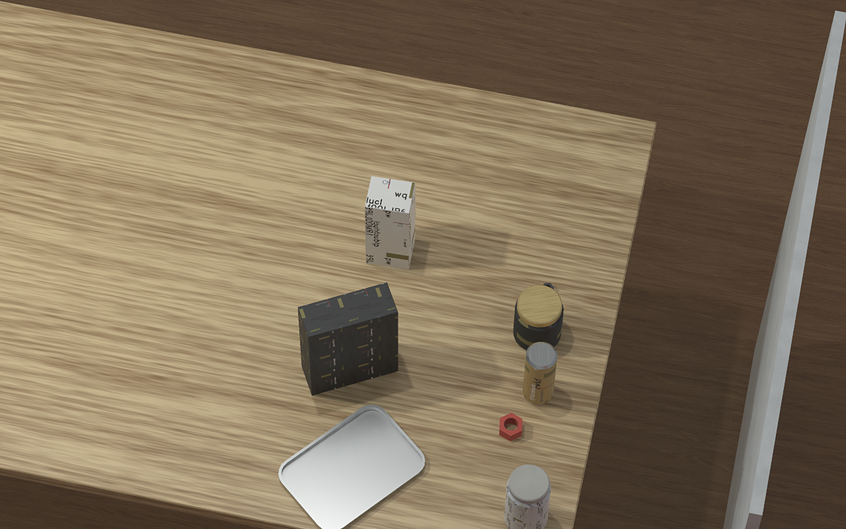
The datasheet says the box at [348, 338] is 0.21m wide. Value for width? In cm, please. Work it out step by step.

Real size ~ 21.0 cm (given)
Answer: 21.0 cm
